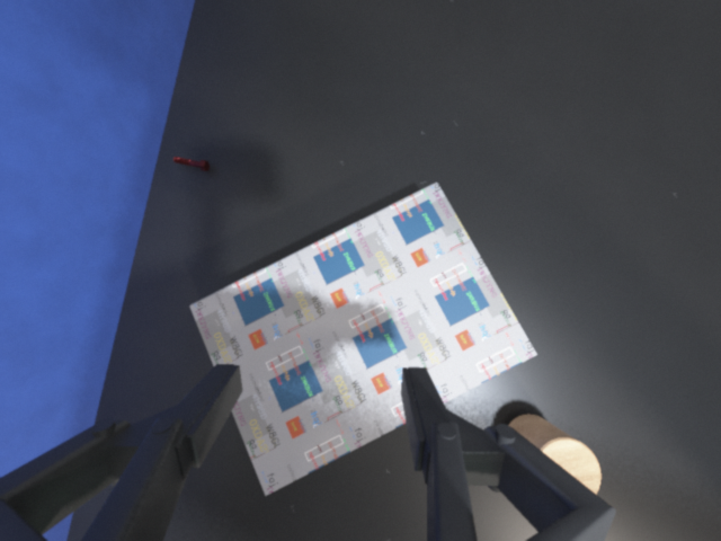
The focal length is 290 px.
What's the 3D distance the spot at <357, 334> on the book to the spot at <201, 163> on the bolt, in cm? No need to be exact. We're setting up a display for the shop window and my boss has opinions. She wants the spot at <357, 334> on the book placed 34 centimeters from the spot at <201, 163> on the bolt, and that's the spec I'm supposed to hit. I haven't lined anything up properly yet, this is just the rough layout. Approx. 18 centimeters
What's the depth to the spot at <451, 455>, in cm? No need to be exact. Approx. 7 centimeters
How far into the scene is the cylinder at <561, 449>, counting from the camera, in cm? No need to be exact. Approx. 16 centimeters
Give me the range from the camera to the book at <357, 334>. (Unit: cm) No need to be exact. Approx. 18 centimeters
